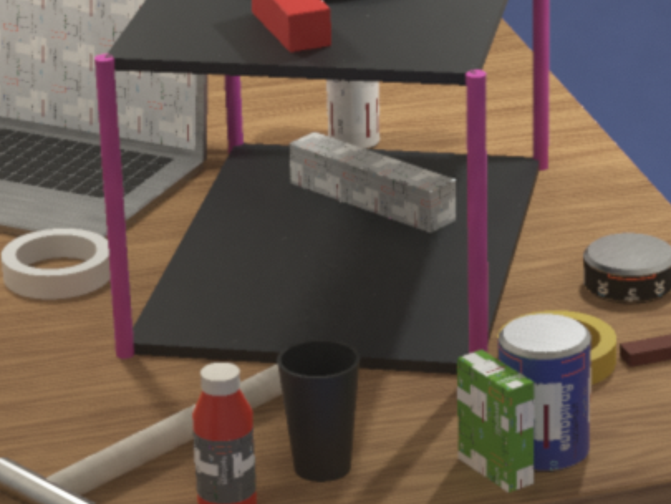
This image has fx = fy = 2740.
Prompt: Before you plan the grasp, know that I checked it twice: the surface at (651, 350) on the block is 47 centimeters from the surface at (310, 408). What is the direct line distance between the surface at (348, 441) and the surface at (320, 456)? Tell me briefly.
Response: The 3D distance between the surface at (348, 441) and the surface at (320, 456) comes to 3 centimeters.

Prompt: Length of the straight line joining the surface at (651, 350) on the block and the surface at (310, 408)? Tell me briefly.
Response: From the surface at (651, 350) on the block to the surface at (310, 408) it is 47 centimeters.

